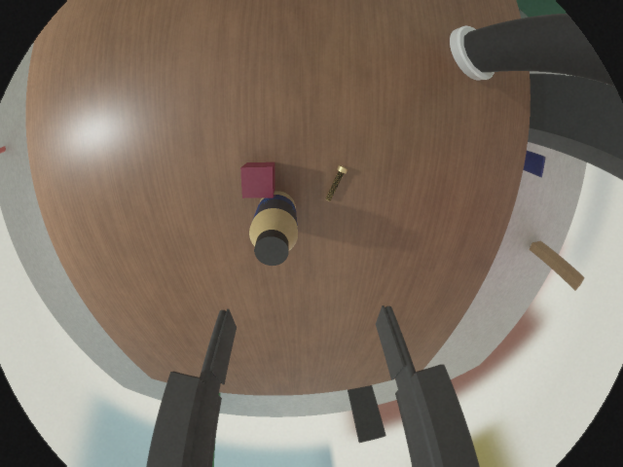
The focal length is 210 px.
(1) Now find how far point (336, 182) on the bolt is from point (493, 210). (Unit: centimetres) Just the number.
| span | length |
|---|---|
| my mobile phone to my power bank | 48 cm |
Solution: 33.2
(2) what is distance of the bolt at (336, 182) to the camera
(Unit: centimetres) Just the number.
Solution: 24.7
